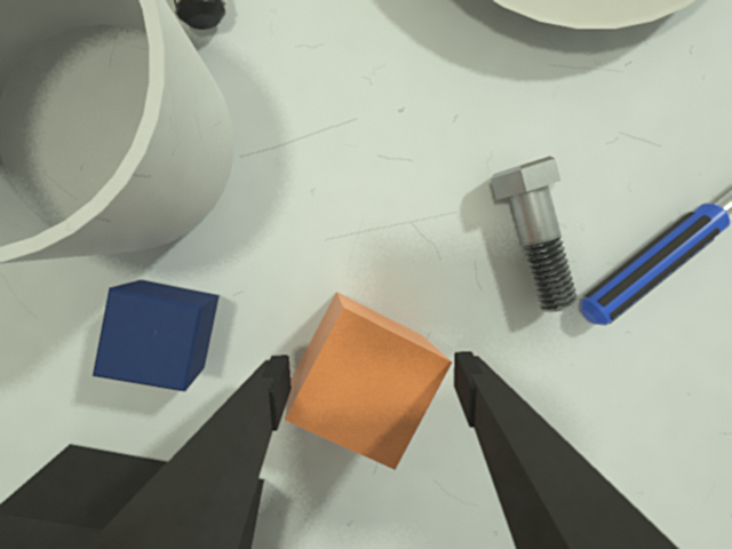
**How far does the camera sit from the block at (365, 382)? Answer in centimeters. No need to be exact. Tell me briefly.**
About 15 centimeters from the camera.

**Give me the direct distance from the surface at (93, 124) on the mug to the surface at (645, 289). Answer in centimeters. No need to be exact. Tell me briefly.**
Roughly 23 centimeters.

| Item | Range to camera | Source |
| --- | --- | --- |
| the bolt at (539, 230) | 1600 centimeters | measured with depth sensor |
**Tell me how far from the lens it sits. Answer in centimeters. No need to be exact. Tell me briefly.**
1600 centimeters can't be right. It looks like about 18 centimeters.

